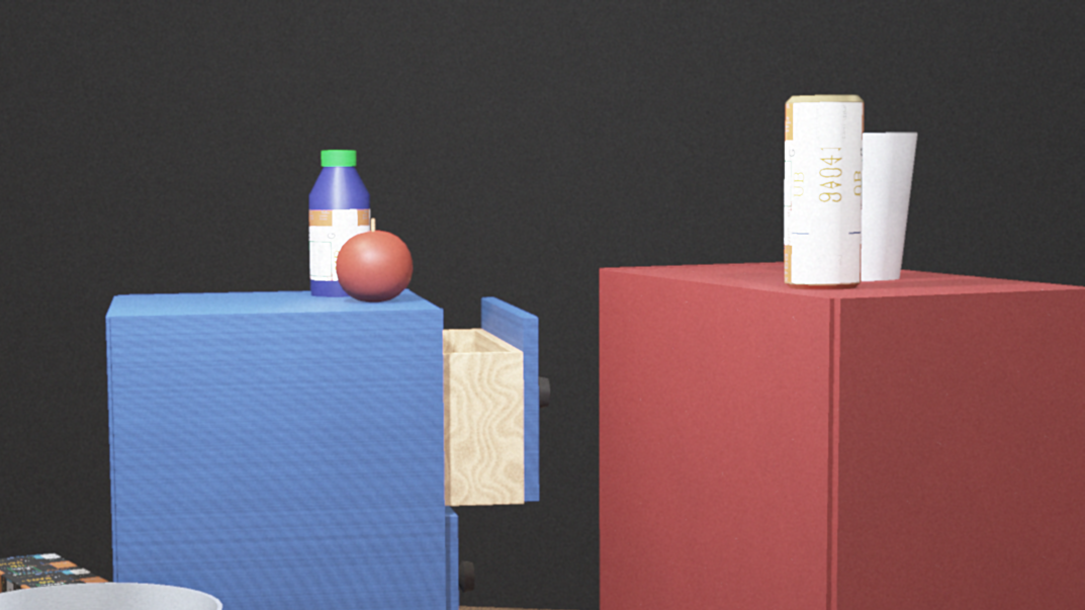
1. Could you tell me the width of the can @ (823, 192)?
0.05 m
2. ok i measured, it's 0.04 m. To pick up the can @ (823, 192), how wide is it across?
0.04 m
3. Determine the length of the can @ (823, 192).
0.1 m
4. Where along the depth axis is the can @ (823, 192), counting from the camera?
1.13 m
